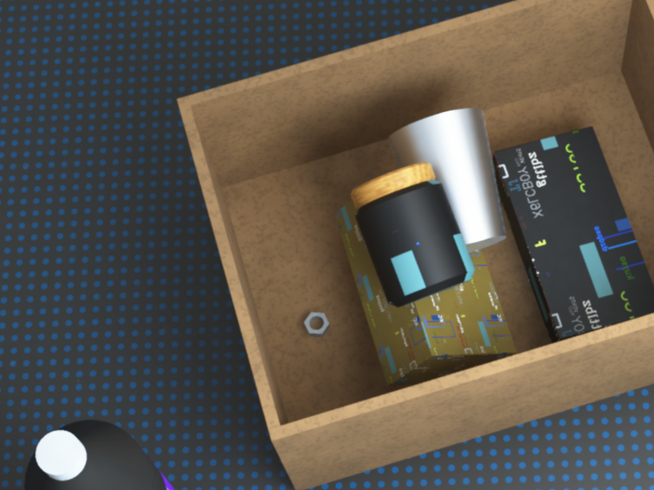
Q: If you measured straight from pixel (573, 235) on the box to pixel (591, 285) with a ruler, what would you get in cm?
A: 4.8
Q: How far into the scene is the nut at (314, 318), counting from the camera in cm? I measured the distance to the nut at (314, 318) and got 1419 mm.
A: 141.9
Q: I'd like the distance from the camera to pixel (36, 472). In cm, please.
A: 112.4
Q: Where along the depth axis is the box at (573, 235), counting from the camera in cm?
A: 138.7
